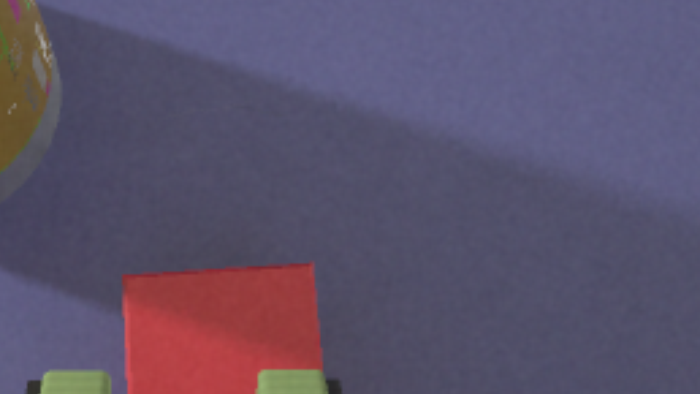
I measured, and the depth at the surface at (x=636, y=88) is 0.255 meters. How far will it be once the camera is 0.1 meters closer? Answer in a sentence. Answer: It works out to 0.155 meters.
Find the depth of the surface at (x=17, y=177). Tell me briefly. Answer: Depth: 0.228 meters.
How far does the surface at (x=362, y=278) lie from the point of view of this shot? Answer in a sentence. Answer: The depth is 0.237 meters.
